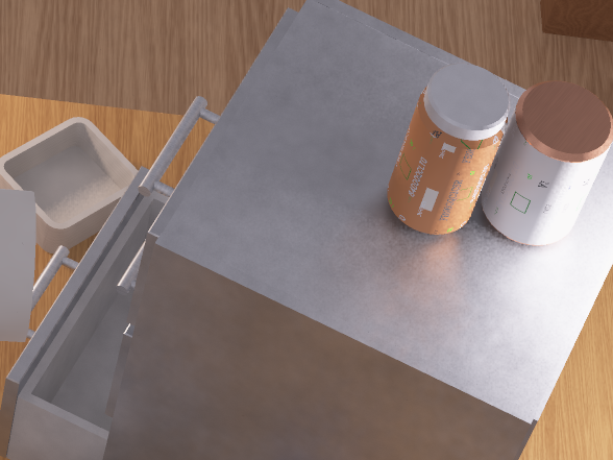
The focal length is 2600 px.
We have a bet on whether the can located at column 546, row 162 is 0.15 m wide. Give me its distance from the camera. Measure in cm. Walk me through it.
Actual size ≈ 7.2 cm
Endpoints: (501, 144), (593, 182)
Size in the image = √((593 - 501)² + (182 - 144)²) = 100 px
Distance = focal length · actual size / size in the image = 2600 · 7.2 / 100 = 187.2 cm
